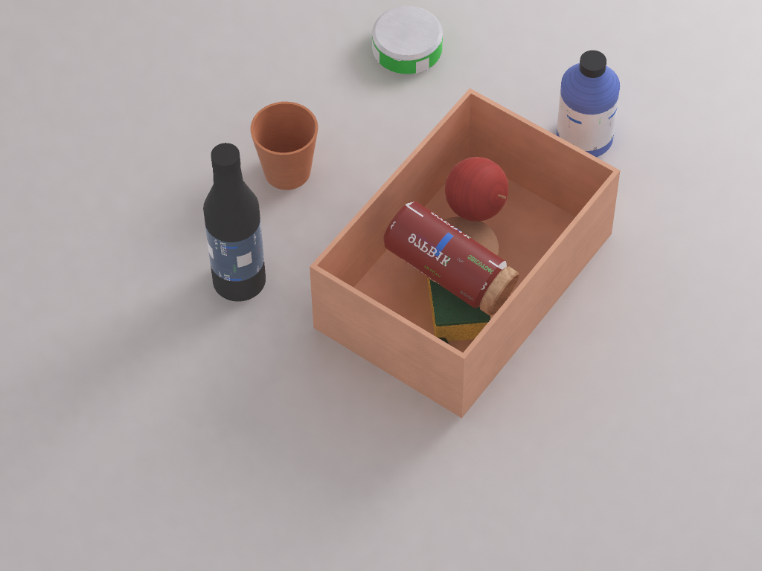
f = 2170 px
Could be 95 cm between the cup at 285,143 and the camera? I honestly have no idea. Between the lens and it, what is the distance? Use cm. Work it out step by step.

Physical span ≈ 6.7 cm
Endpoints: (254, 145), (314, 145)
Apparent span = 314 − 254 = 60 px
Depth = focal length × physical span ÷ apparent span = 2170 × 6.7 ÷ 60 = 242.3 cm
